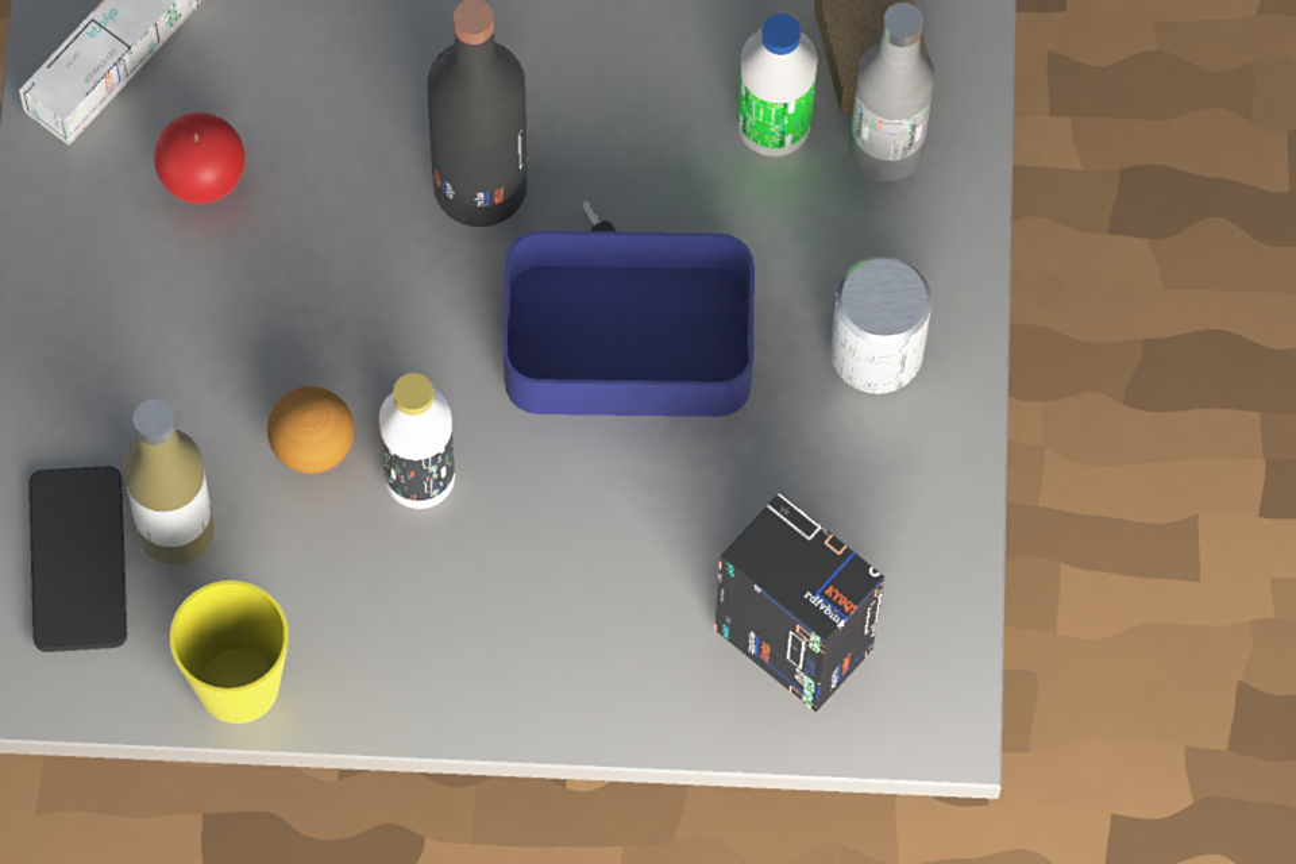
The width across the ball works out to 0.07 metres.
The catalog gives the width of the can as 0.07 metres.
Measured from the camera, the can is 3.87 metres away.
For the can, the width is 0.07 metres.
